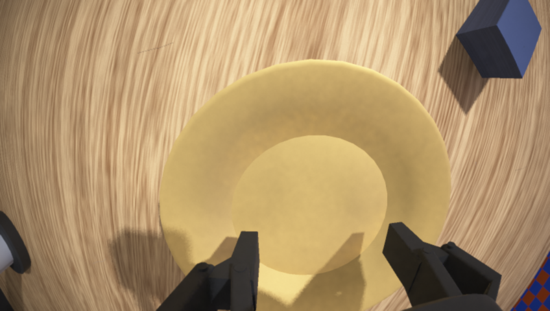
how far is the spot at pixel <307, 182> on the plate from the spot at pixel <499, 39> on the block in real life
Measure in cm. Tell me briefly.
Approximately 14.7 cm.

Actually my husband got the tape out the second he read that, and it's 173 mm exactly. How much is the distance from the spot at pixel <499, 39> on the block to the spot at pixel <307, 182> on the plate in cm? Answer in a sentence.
It comes to 17.3 cm.

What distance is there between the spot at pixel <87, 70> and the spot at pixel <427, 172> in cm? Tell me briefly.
Straight line: 26.3 cm.

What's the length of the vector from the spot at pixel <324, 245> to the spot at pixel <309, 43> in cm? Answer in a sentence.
I get 14.4 cm.

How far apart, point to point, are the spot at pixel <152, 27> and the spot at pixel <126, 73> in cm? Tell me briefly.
Straight line: 3.8 cm.

